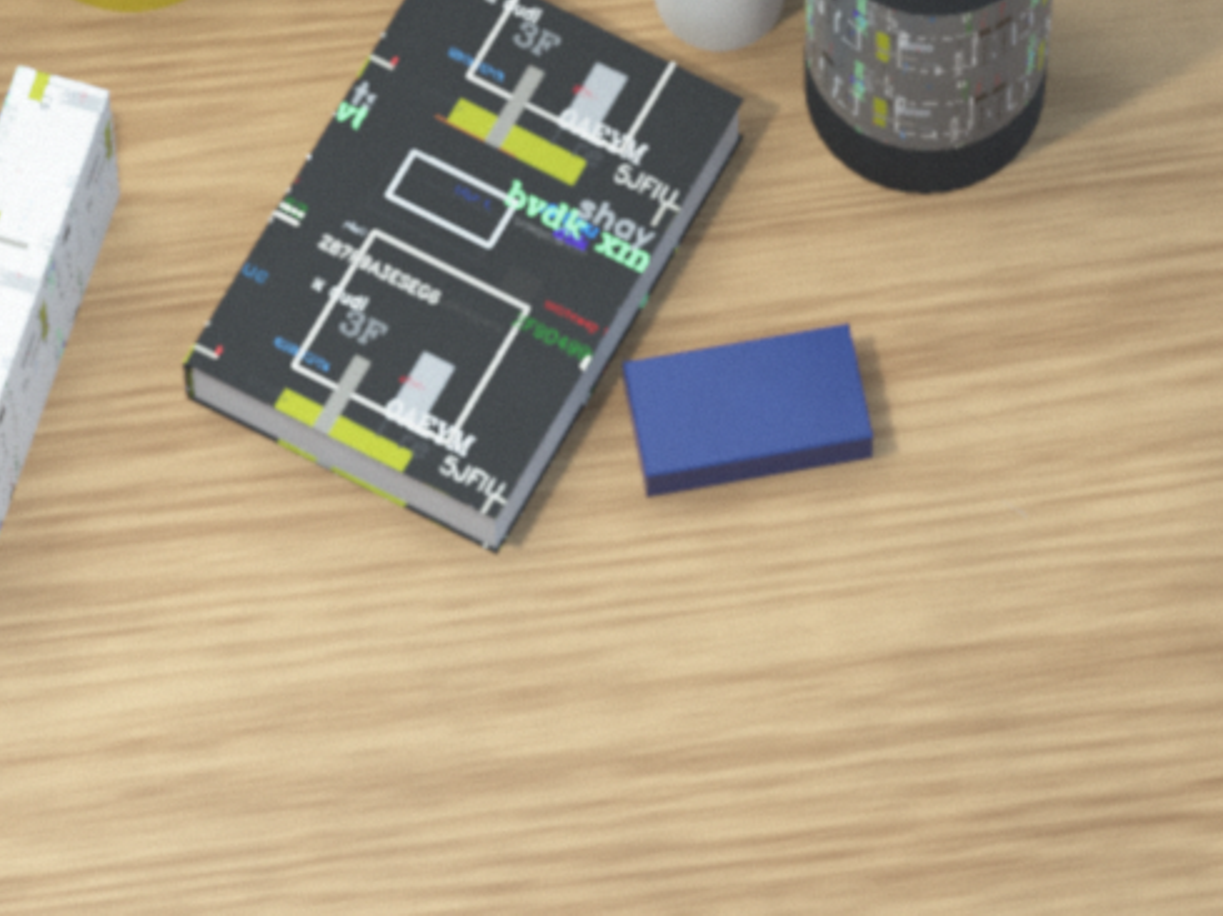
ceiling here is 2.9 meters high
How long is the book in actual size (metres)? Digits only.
0.19

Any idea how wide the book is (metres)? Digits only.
0.13

